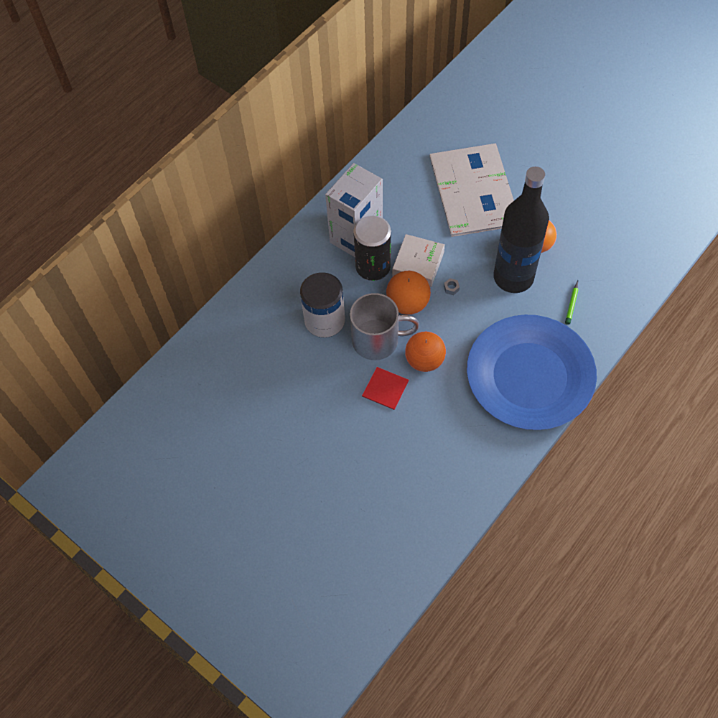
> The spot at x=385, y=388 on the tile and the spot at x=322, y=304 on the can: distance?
approx. 0.6 feet
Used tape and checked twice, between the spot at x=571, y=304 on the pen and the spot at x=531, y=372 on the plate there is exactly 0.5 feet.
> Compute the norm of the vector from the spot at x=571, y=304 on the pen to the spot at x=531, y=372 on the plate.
0.5 feet
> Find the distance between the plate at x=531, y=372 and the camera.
approx. 5.4 feet
